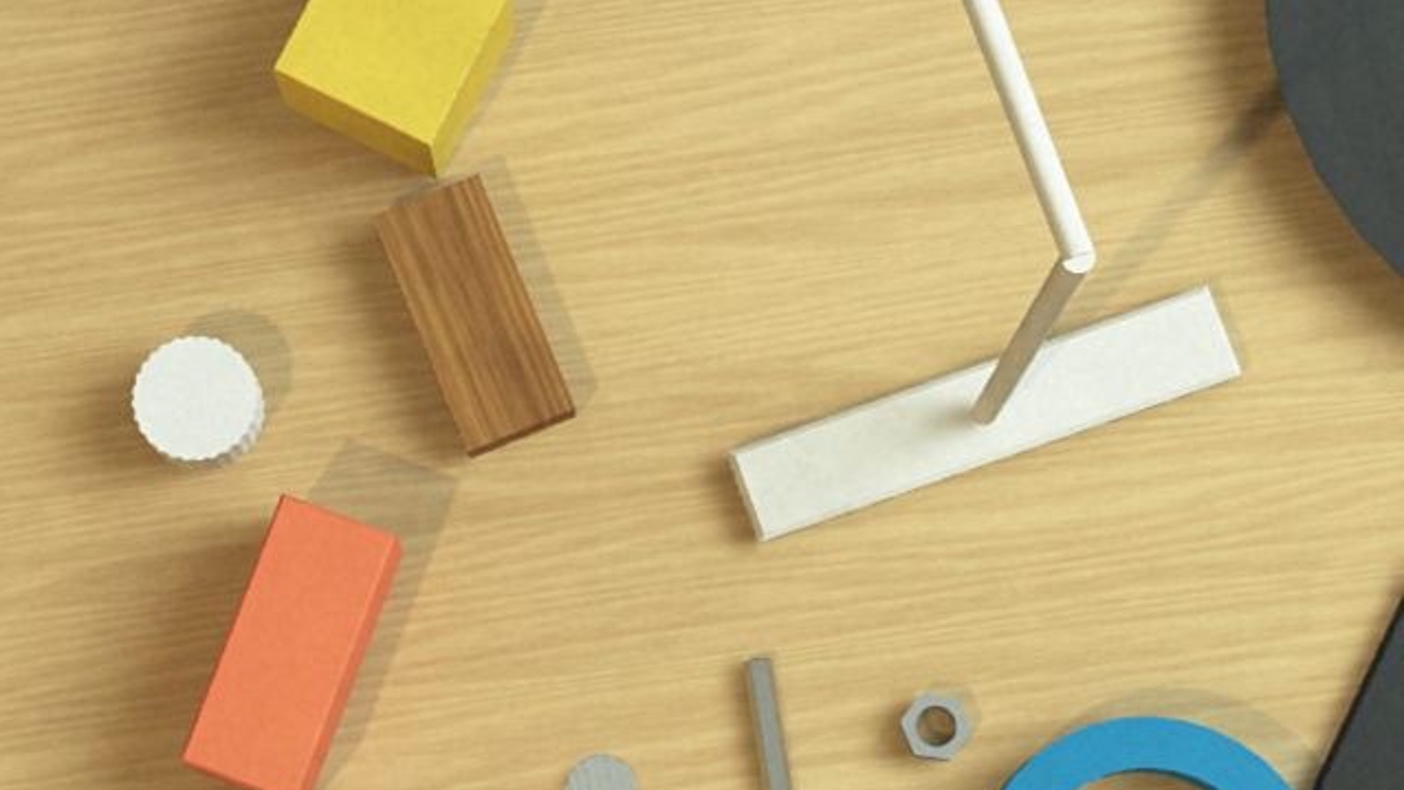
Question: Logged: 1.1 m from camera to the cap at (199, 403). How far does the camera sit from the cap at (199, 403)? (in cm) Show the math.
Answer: Distance ≈ 110.0 cm (from the question)
Answer: 110.0 cm
